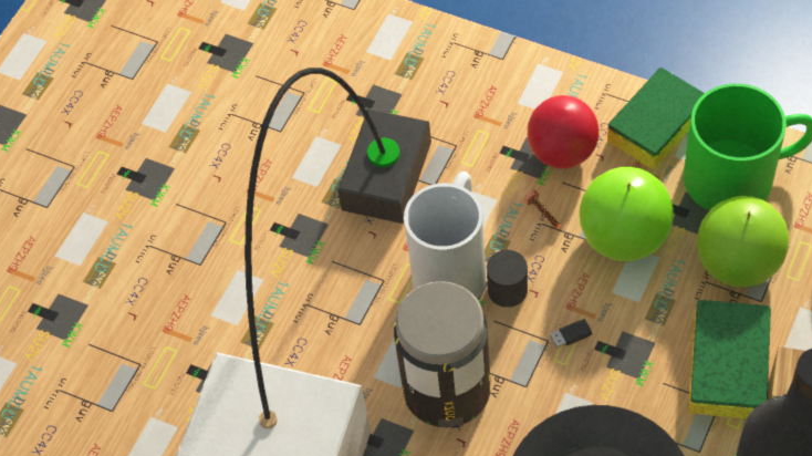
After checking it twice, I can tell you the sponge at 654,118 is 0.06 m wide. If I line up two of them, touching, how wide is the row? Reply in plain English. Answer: That would be 0.12 m.
